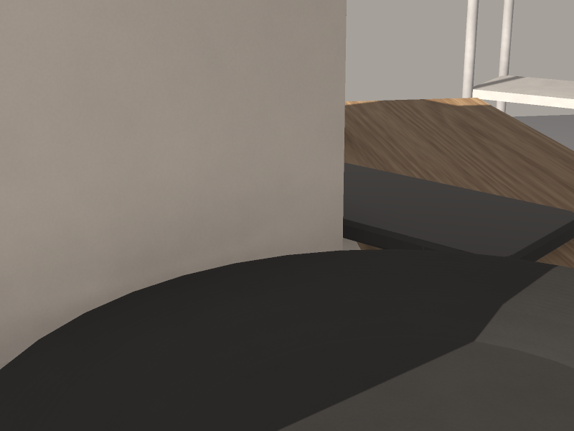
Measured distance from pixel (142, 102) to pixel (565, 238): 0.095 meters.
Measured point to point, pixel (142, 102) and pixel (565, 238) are 0.095 meters apart.
